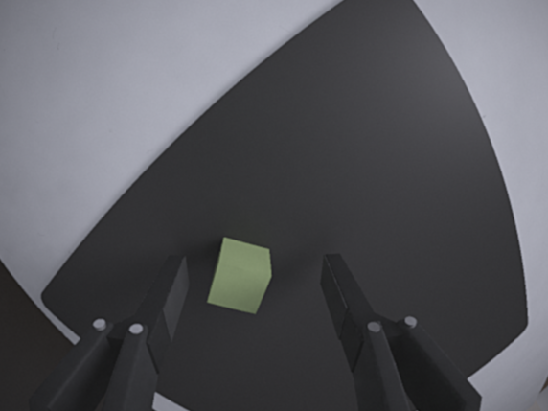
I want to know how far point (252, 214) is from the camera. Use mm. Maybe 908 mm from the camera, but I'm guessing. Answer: The camera sees point (252, 214) at a depth of 147 mm.
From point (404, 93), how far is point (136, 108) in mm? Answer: The Euclidean distance from point (404, 93) to point (136, 108) measures 135 mm.
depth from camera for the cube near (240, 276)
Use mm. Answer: The cube near (240, 276) is at a depth of 130 mm.
